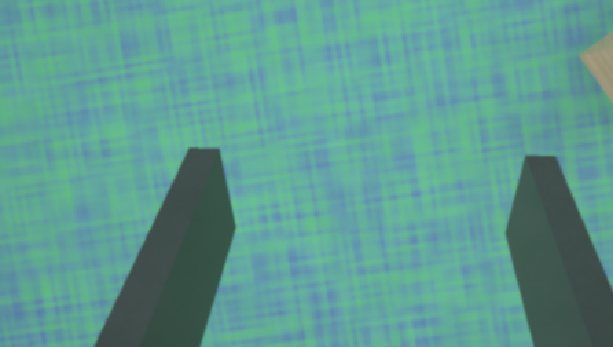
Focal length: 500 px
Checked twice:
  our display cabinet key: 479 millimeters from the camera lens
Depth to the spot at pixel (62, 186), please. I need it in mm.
312 millimeters.
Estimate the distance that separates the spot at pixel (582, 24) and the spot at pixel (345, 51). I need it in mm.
131 millimeters.
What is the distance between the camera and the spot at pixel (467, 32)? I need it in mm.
262 millimeters.
